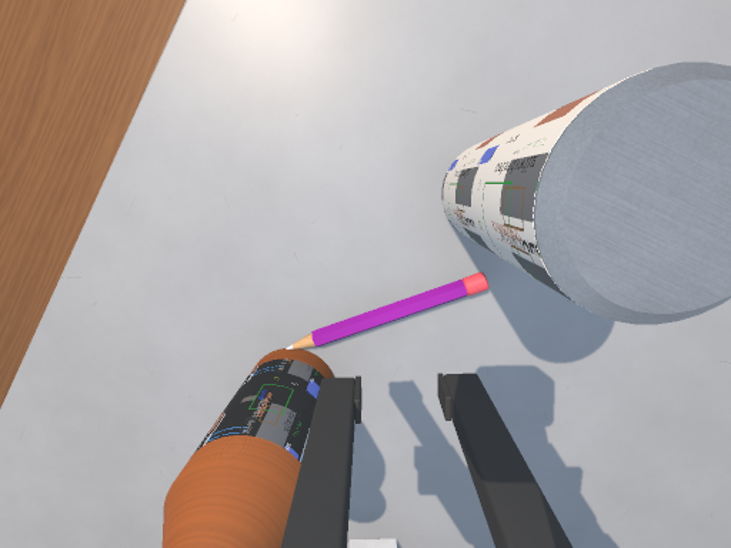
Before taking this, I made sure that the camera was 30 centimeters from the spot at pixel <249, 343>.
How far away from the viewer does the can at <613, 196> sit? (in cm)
9.3
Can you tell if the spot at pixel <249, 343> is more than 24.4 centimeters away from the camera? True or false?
True.
